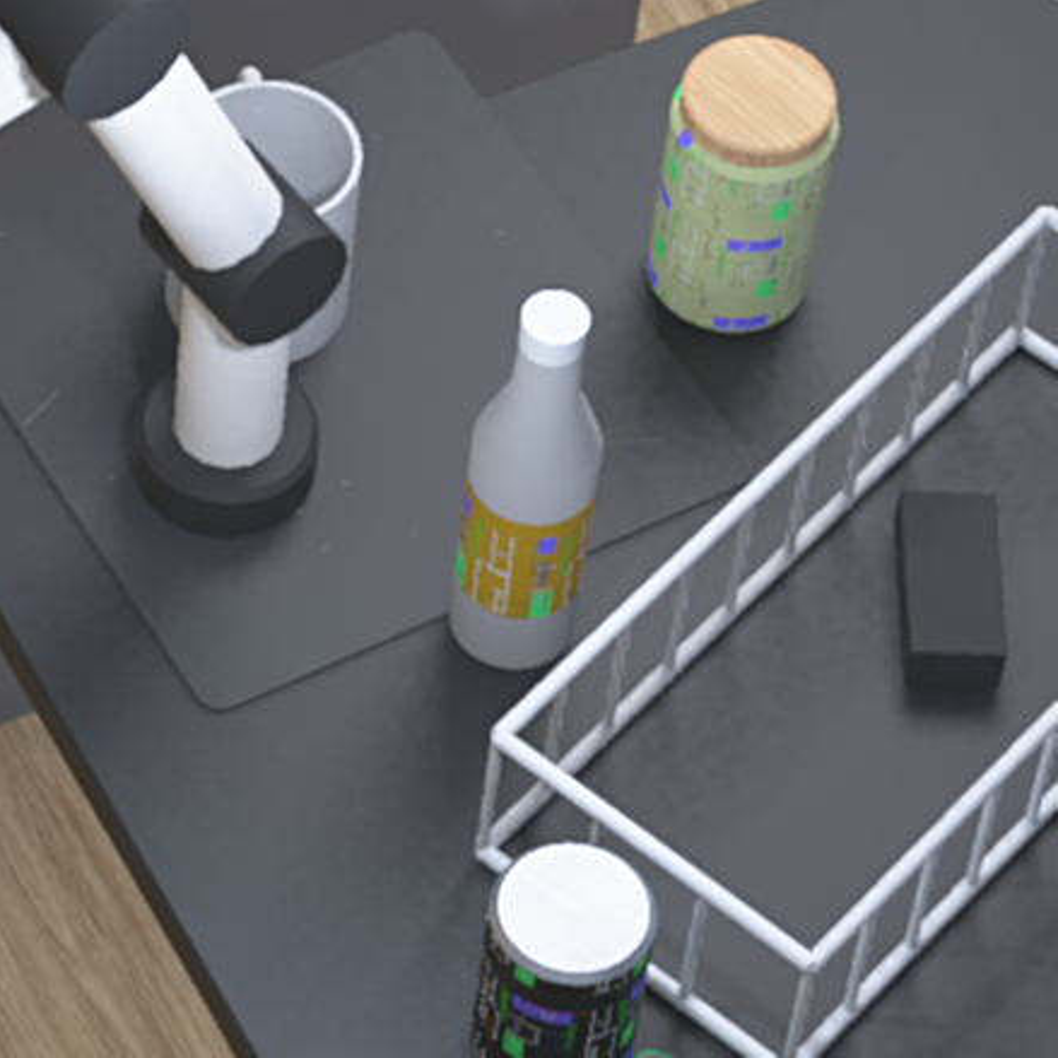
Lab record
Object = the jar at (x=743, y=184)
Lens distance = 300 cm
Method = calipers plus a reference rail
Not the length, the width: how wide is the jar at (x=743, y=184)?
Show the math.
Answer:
Depth = 300.0 cm, as given
Endpoints: (663, 168), (824, 198)
Size in the image = √((824 − 663)² + (198 − 168)²) = 164 px
Focal length ≈ 6240 px
Real size = depth × size in the image / focal length = 300.0 × 164 / 6240 = 7.9 cm
